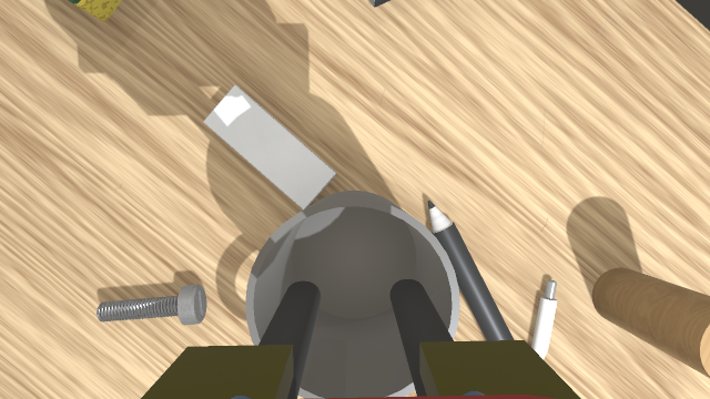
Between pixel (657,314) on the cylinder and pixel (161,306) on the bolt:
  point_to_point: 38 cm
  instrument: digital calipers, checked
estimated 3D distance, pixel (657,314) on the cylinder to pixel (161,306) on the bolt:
38 cm.
